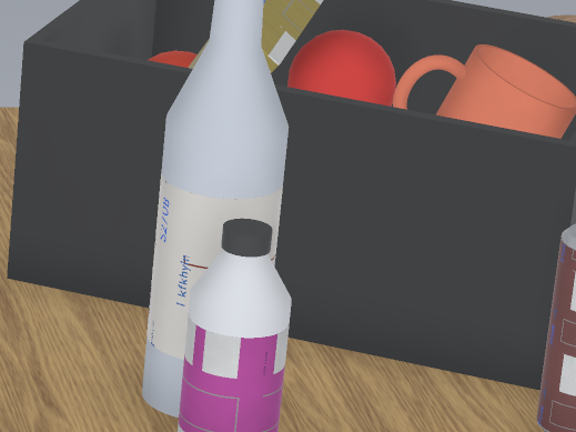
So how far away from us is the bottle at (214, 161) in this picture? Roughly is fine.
2.1 meters
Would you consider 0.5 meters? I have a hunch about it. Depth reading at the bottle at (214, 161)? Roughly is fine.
2.1 meters
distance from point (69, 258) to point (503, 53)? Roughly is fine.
0.3 meters
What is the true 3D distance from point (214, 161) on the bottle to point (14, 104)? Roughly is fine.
2.9 meters
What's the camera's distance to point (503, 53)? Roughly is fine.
2.4 meters
